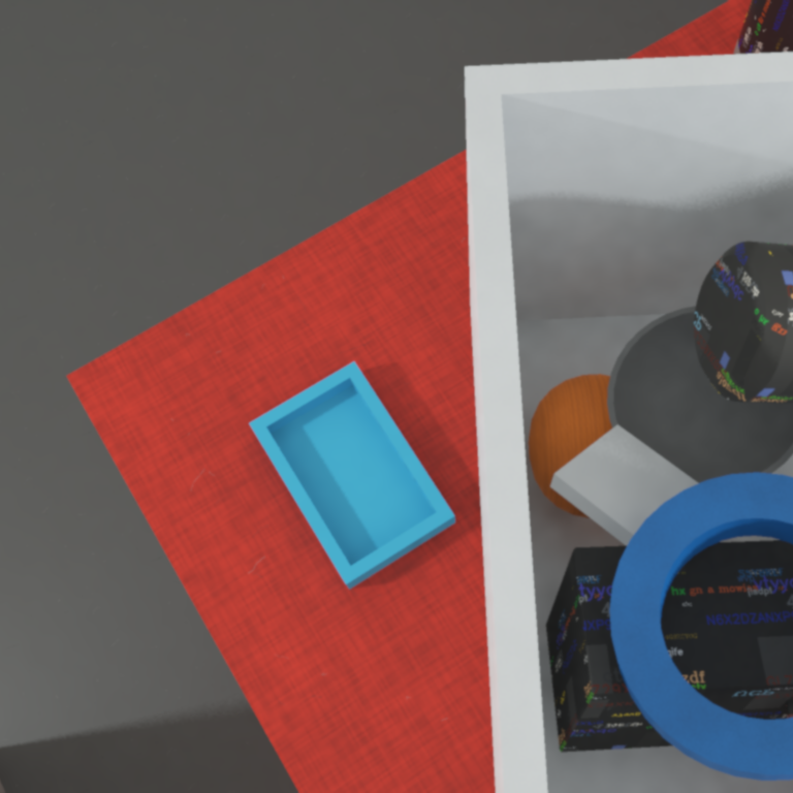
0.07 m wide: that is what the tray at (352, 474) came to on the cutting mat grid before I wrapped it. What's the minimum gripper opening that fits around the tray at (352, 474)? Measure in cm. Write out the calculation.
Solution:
Real size = 7.0 cm (from the question)
There's nothing to calculate: the width is 7.0 cm.
